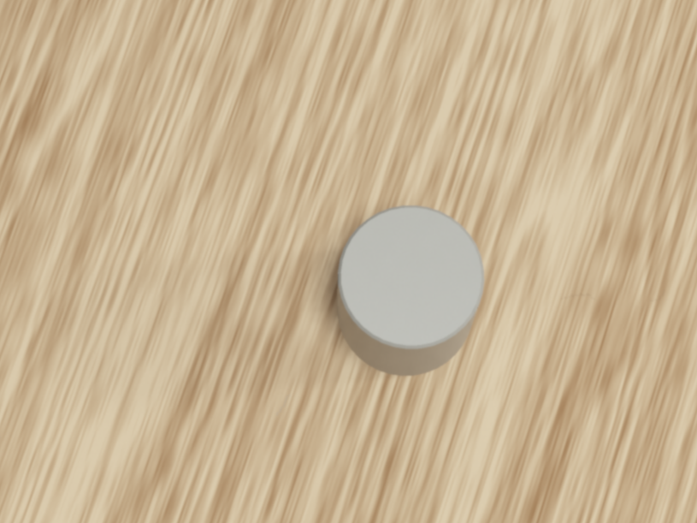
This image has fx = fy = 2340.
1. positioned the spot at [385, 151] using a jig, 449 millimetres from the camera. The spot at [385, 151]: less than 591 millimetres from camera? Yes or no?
Yes
